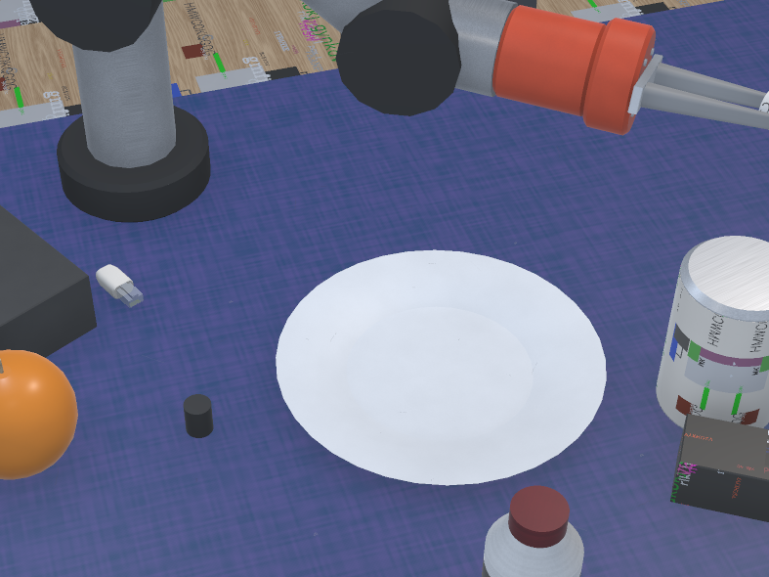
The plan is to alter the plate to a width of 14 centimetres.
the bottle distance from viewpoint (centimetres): 75.4
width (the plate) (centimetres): 20.9
